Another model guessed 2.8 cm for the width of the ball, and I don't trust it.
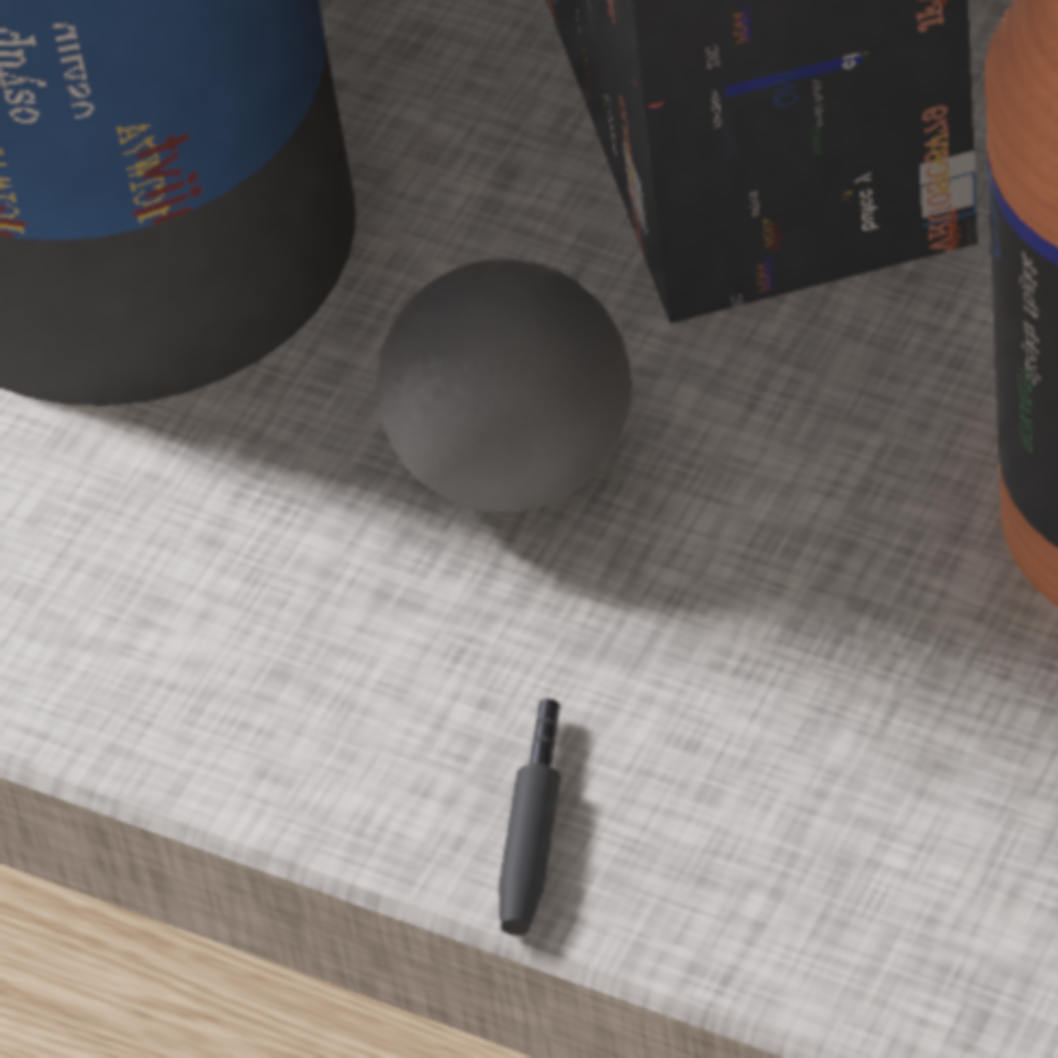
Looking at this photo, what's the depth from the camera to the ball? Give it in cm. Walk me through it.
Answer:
Physical size ≈ 3.9 cm
Opposite edges: (377, 384), (631, 384)
Apparent size = 631 - 377 = 254 px
Focal length ≈ 4730 px
Distance = focal length * physical size / apparent size = 4730 * 3.9 / 254 = 72.6 cm
